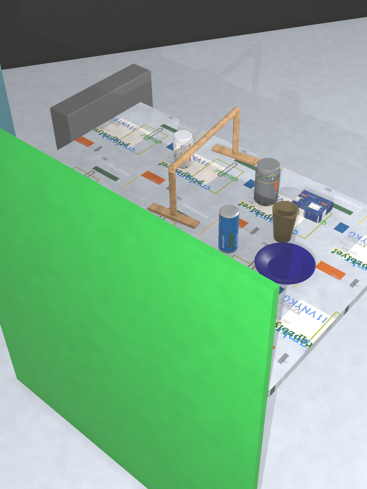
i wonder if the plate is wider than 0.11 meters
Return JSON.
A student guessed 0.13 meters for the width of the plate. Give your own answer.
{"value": true}
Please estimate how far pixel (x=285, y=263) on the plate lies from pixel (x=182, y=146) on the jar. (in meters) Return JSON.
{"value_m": 0.52}
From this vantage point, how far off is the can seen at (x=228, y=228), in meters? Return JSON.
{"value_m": 1.76}
